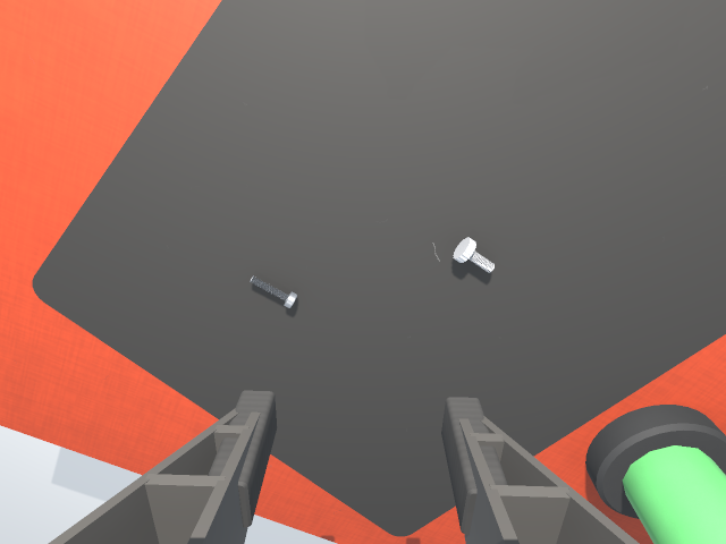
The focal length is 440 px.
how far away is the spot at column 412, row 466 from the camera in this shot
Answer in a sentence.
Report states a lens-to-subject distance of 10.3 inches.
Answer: You said it's 10.3 inches.
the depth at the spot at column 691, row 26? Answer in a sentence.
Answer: The depth is 6.4 inches.
